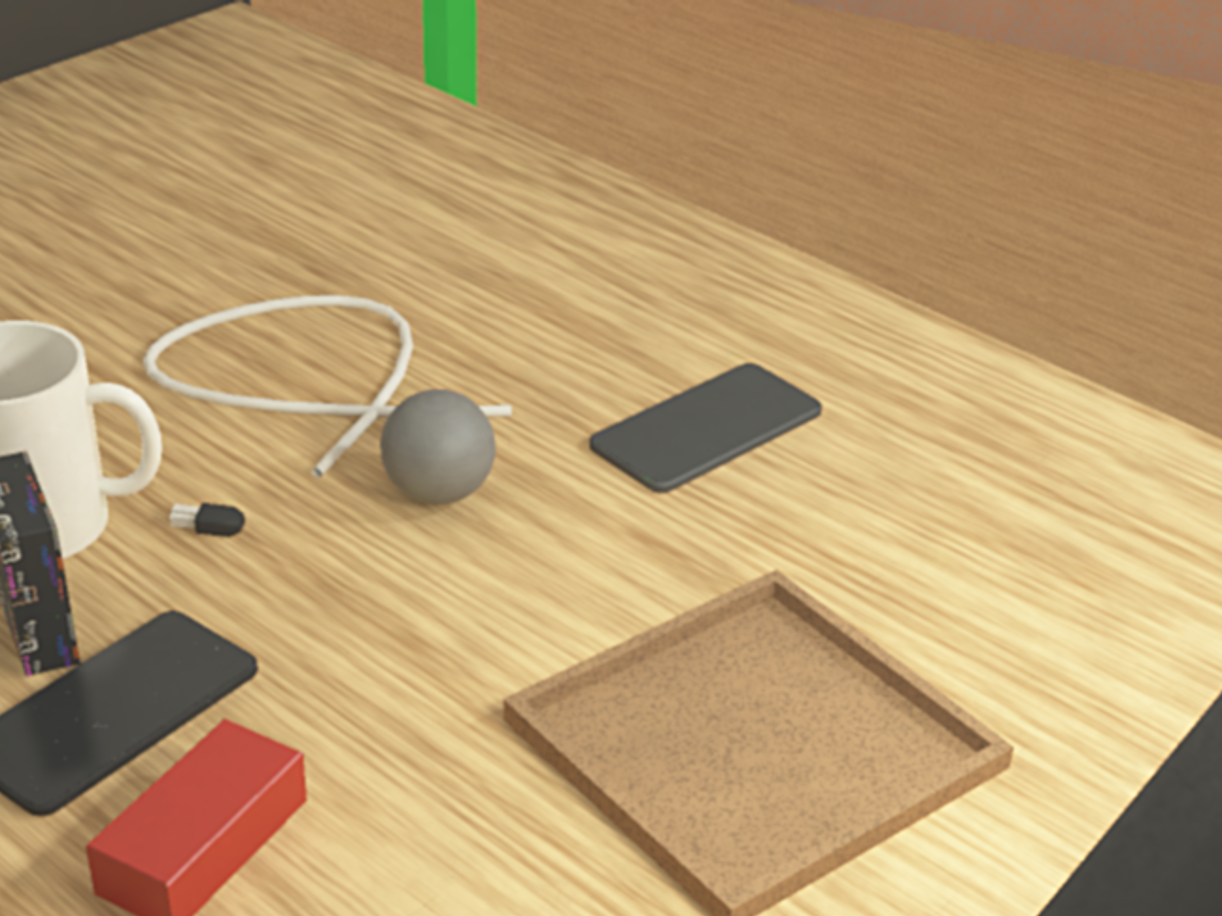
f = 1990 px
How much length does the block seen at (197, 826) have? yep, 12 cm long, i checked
12 cm
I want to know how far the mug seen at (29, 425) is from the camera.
approximately 119.1 cm
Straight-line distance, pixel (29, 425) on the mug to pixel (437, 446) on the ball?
approximately 24.9 cm
